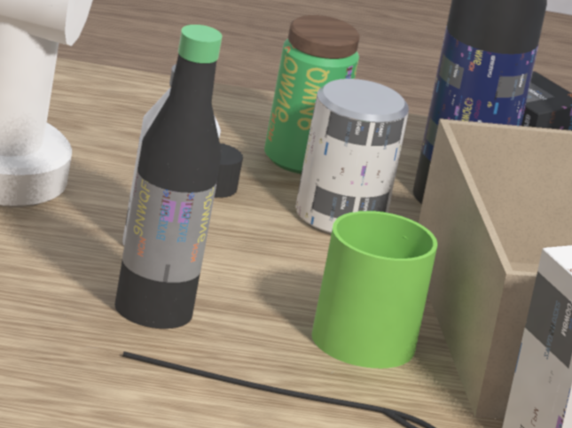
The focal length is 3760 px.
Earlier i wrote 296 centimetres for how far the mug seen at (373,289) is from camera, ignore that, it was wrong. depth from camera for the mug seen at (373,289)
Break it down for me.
Actual size ≈ 12.1 cm
Edges: (359, 365), (389, 214)
Apparent size = √((389 − 359)² + (365 − 214)²) = 154 px
Distance from the camera = focal length × actual size ÷ apparent size = 3760 × 12.1 ÷ 154 = 295.4 cm
